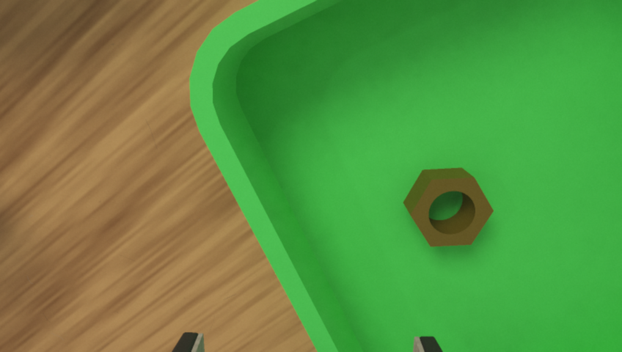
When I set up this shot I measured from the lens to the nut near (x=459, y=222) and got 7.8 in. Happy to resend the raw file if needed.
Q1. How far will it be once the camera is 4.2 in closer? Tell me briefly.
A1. Going by the figure you gave, it's 3.6 in.

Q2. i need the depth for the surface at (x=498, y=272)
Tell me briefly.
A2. The depth of the surface at (x=498, y=272) is 8.5 in.

